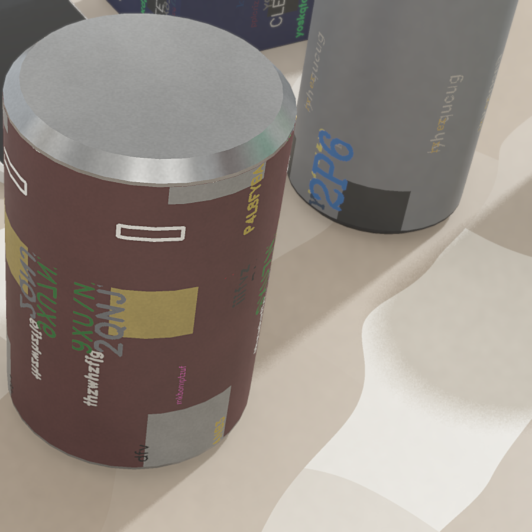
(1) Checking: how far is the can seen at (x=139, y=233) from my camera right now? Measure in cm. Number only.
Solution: 29.6
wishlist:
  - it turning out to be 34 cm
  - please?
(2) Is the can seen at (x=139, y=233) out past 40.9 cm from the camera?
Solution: no
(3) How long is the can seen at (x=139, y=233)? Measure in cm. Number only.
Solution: 12.6
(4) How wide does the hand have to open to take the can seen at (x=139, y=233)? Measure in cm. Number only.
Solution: 7.1
